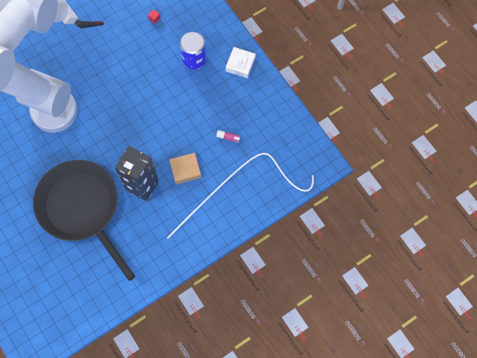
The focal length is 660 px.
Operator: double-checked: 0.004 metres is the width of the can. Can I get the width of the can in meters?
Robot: Roughly 0.07 metres. The 0.004 metres figure must have the wrong number or unit.
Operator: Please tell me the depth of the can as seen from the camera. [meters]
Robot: About 1.94 metres.
